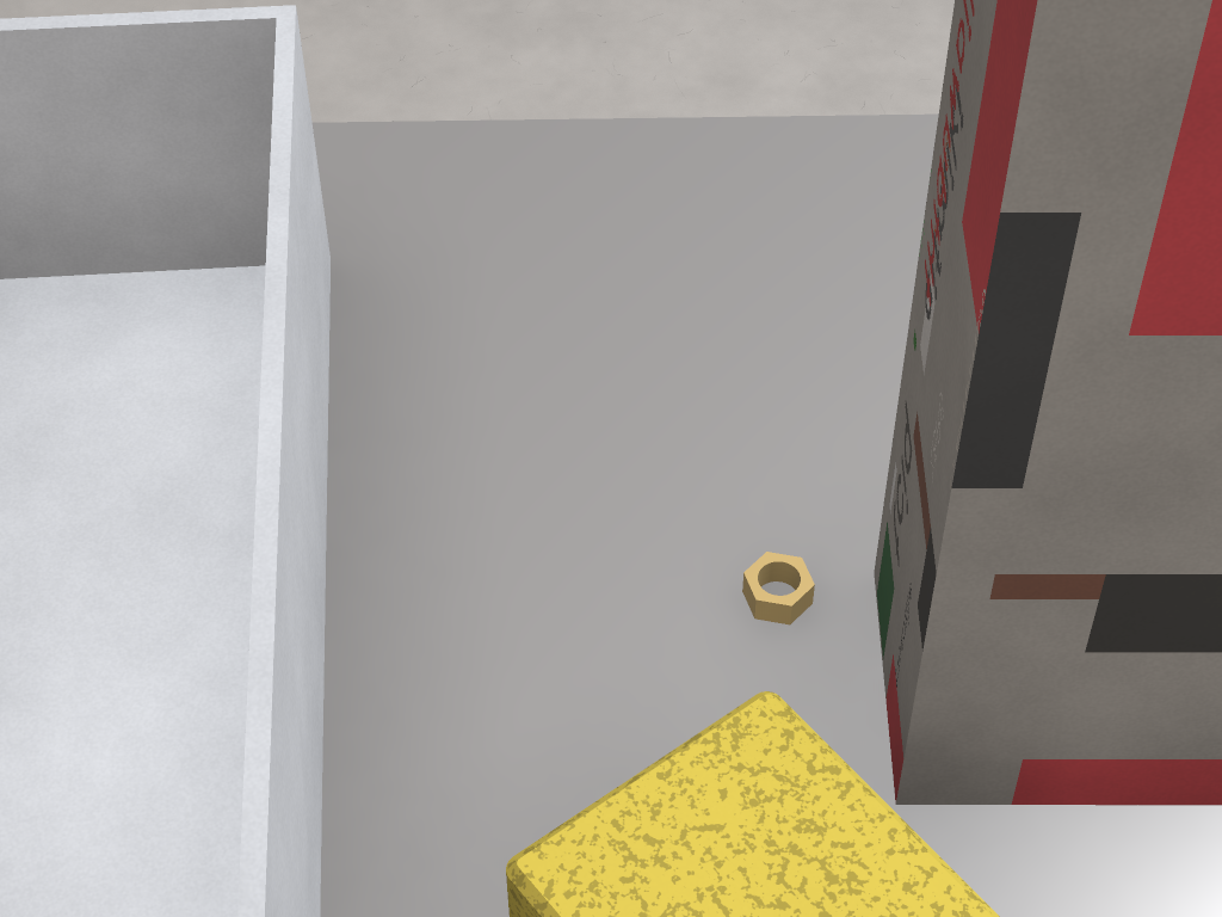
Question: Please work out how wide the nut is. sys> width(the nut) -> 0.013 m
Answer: 0.013 m

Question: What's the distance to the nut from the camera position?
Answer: about 0.42 m

